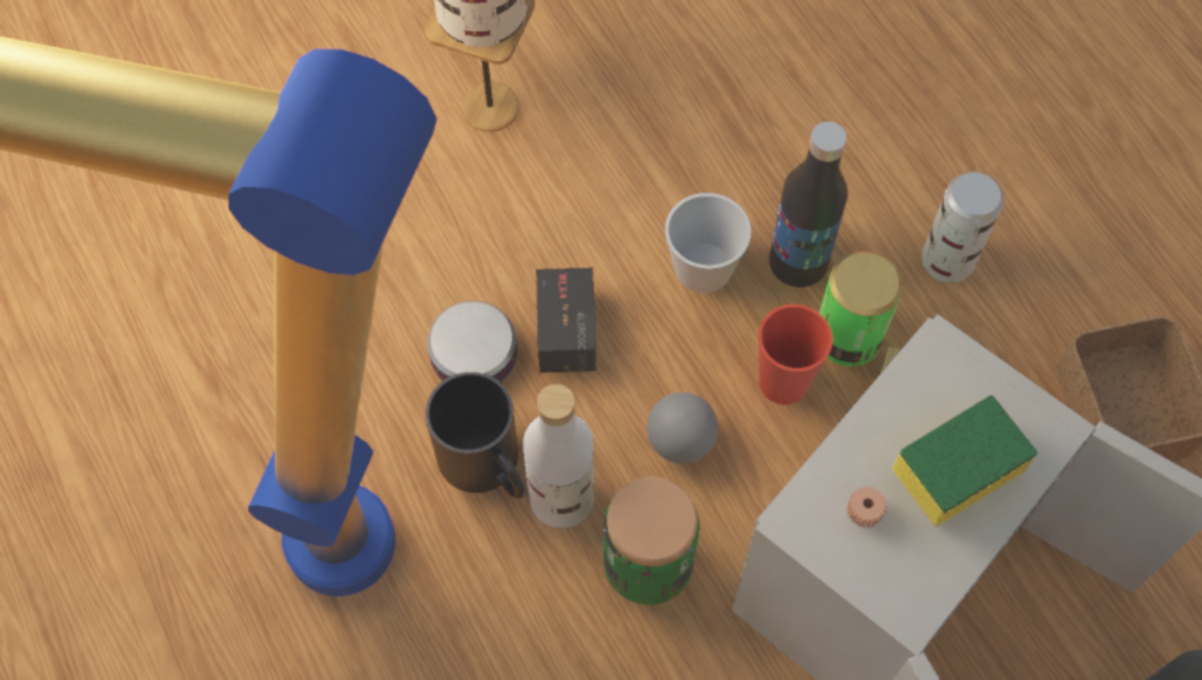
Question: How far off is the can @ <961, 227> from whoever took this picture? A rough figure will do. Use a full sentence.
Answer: The camera is separated from the can @ <961, 227> by 1.5 meters.

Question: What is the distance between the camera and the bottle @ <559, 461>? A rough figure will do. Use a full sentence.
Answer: The camera sees the bottle @ <559, 461> at a depth of 1.3 meters.

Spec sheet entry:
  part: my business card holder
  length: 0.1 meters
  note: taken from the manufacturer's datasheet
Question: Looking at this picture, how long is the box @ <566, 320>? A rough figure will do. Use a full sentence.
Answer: The true length of the box @ <566, 320>, not its pixel size, is 0.1 meters.

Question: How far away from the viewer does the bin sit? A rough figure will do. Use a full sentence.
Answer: The camera sees the bin at a depth of 1.5 meters.

